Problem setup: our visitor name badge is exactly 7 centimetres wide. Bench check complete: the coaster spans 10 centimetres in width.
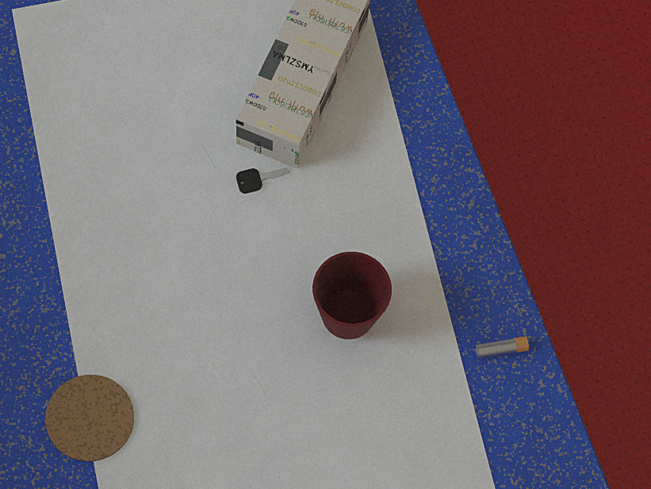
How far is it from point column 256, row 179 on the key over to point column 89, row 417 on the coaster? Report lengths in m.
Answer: 0.35
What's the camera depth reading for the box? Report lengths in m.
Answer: 2.16
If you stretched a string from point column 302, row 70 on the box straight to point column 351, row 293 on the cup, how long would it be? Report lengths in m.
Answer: 0.27
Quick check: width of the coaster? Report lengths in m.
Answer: 0.1
